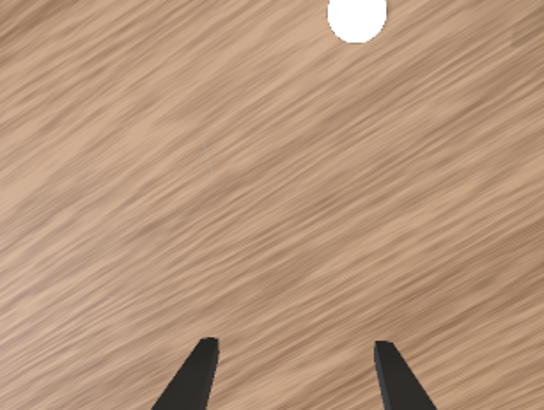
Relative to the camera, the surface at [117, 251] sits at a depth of 223 mm.
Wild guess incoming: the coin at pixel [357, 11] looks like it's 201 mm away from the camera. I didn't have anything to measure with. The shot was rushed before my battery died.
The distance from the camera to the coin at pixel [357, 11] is 193 mm.
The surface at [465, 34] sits 194 mm from the camera.
